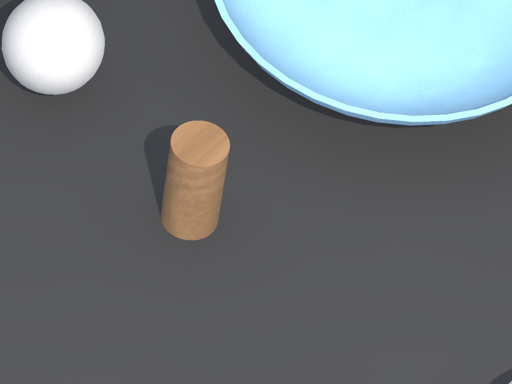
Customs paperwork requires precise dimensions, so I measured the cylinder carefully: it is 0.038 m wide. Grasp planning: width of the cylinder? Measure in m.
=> 0.038 m
